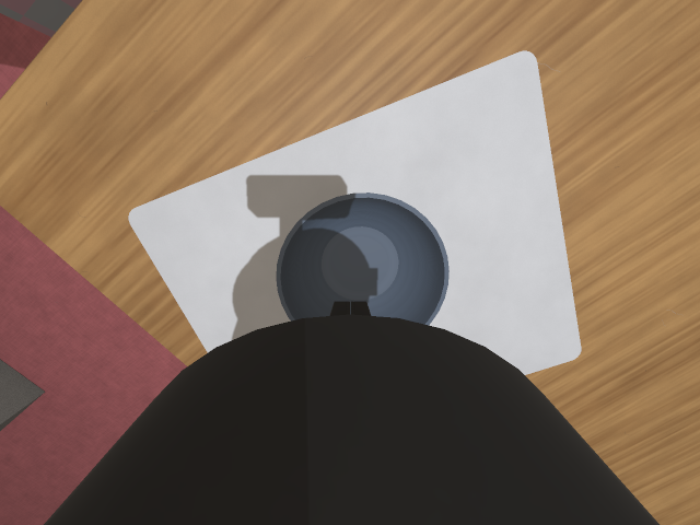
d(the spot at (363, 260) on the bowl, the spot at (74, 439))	165.6 cm
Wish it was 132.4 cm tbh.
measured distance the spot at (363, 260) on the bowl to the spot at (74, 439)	165.6 cm
